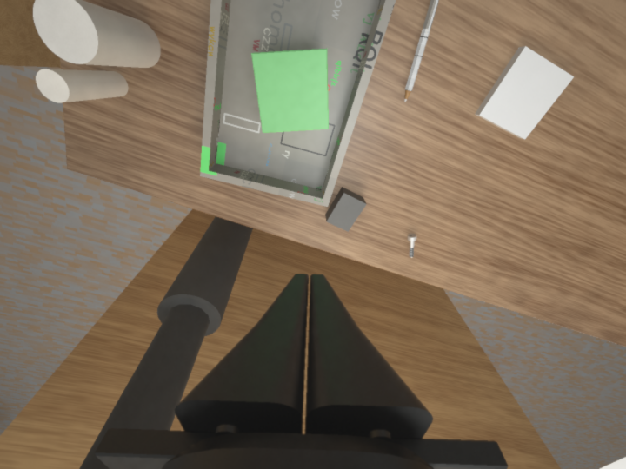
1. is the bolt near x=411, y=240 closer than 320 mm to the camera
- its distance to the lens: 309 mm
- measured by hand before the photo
yes
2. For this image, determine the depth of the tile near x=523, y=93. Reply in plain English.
The tile near x=523, y=93 is at a depth of 235 mm.
